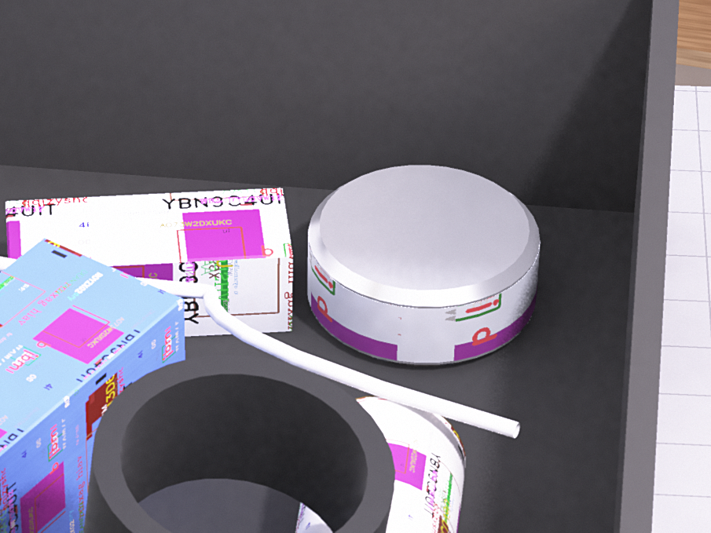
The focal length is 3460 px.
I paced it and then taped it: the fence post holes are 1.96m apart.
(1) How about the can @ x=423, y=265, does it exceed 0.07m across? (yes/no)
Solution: Yes
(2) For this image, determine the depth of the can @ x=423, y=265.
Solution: The depth is 1.25m.
